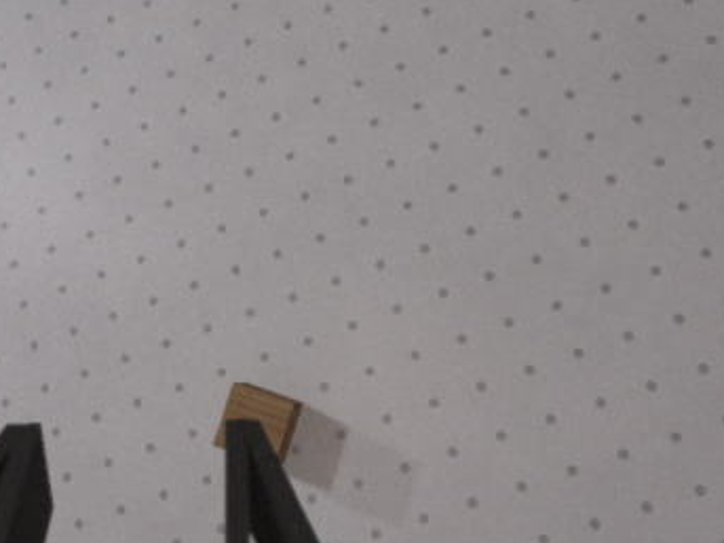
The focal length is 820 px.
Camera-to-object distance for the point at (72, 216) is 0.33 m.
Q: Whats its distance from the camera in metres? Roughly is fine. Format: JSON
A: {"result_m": 0.33}
